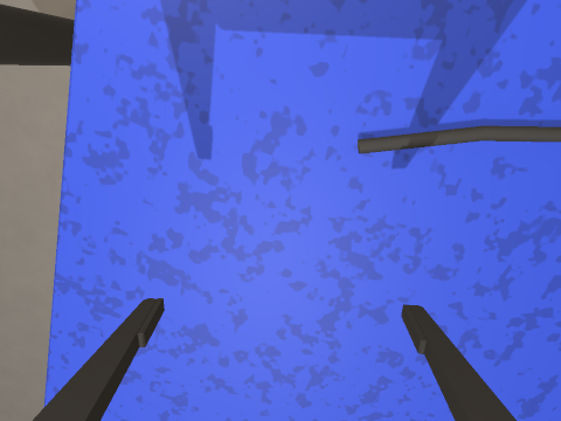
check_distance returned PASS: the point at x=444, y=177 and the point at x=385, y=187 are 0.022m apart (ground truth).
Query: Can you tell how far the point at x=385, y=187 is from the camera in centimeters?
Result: Approximately 13.5 cm.
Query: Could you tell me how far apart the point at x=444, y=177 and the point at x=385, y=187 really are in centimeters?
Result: 2.2 cm.
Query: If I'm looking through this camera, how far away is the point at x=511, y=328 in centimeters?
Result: Approximately 15.5 cm.
